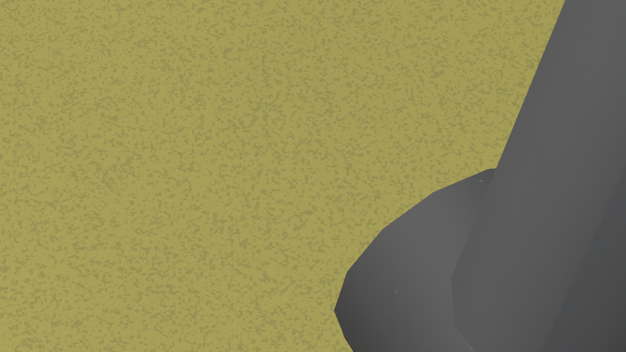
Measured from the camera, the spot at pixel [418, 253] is 28in away.
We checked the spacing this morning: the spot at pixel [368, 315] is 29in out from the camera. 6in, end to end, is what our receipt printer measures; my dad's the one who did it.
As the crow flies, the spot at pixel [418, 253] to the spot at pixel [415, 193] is 7in.
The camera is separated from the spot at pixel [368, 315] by 29in.
